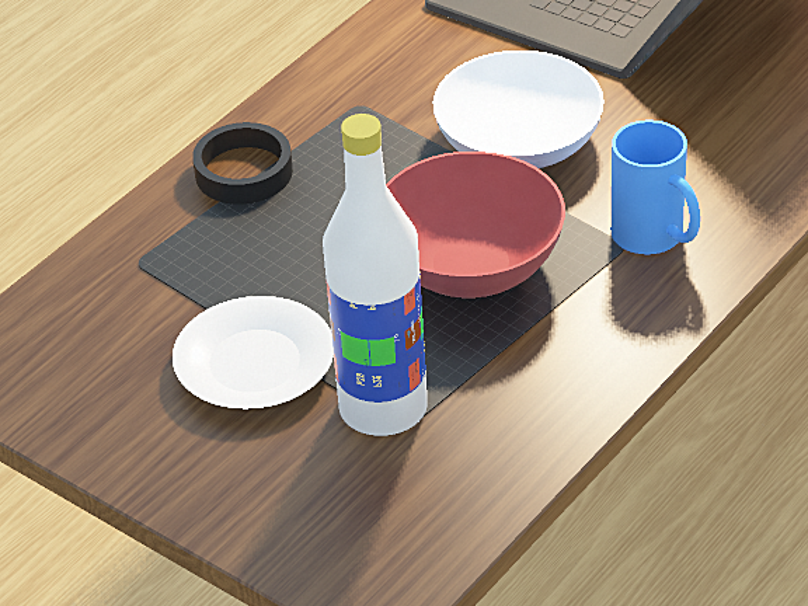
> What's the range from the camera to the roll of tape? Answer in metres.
2.18
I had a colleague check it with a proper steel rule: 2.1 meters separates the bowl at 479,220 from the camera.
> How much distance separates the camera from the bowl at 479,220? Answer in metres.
2.1
